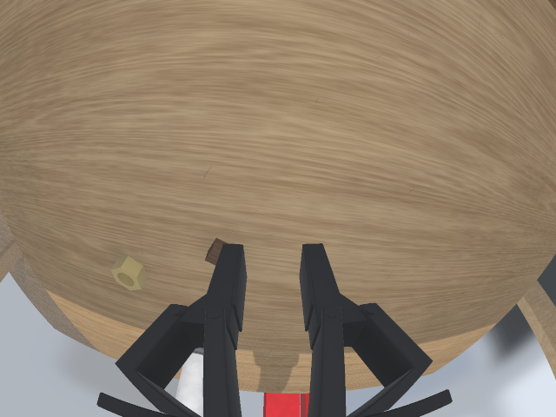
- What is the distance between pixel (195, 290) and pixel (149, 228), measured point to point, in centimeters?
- roughly 10 cm
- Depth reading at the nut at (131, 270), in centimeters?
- roughly 22.2 cm
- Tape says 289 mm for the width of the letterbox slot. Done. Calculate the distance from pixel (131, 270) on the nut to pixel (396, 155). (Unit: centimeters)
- roughly 29.4 cm
